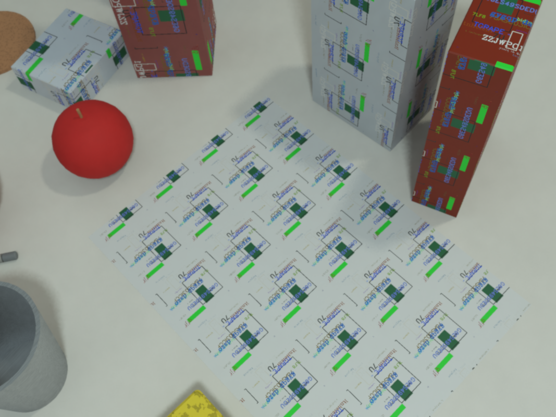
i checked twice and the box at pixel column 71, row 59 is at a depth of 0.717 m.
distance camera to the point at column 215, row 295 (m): 0.608
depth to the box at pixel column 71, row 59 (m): 0.717
